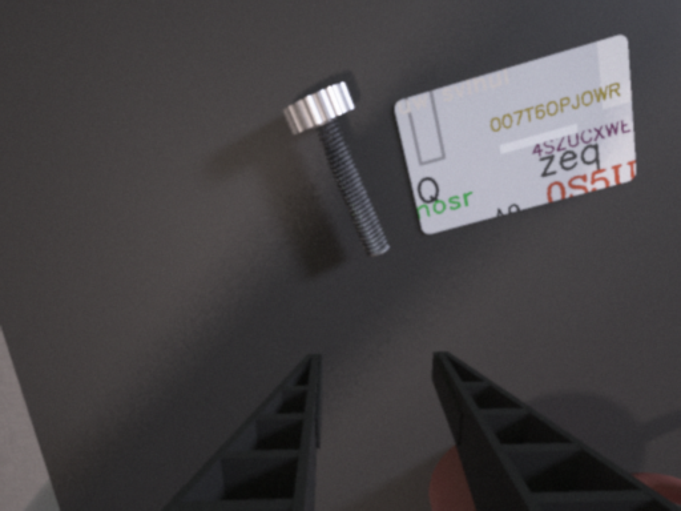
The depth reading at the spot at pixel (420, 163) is 16.6 cm.
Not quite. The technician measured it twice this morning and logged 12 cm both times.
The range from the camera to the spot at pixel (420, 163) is 12 cm.
